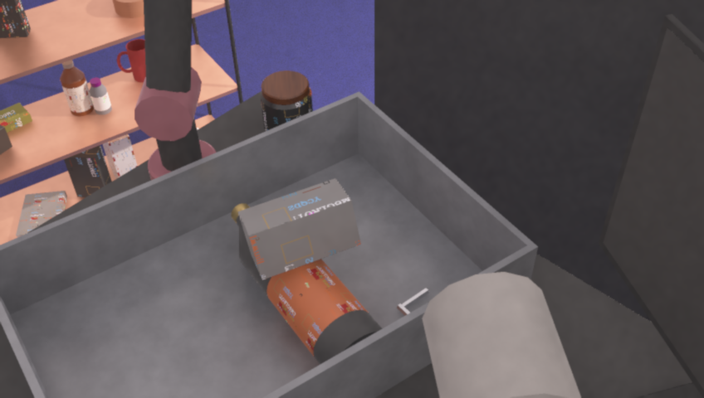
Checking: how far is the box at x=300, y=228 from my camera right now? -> 100.3 centimeters
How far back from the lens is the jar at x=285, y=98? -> 126.5 centimeters
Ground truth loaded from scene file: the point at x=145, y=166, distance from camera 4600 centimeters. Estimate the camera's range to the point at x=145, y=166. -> 4600 centimeters can't be right. It looks like about 132 centimeters.
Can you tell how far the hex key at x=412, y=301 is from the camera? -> 109.6 centimeters
